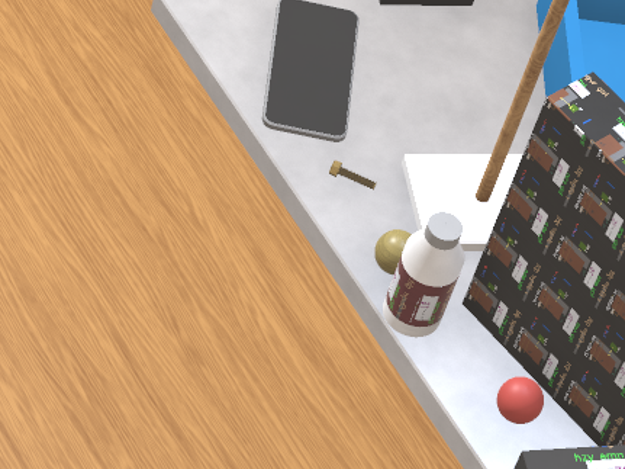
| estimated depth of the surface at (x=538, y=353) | 247 cm |
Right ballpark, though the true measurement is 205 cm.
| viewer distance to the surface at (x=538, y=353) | 205 cm |
